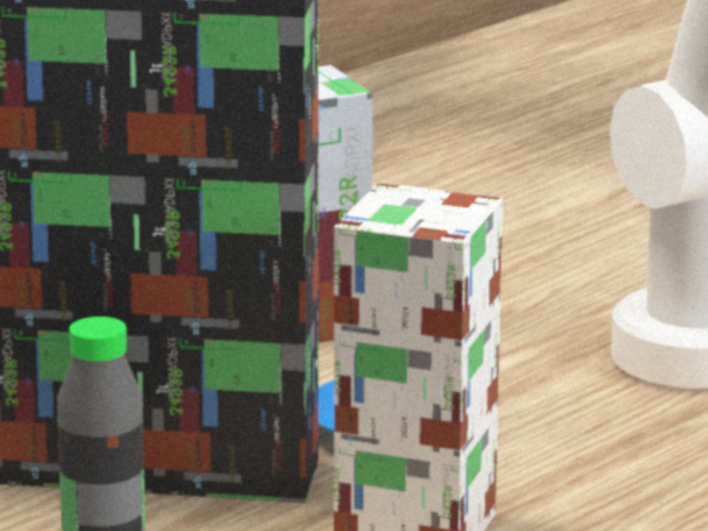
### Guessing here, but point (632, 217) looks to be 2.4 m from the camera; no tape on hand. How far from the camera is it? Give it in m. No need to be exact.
2.1 m

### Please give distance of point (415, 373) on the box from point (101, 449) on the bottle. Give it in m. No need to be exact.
0.2 m

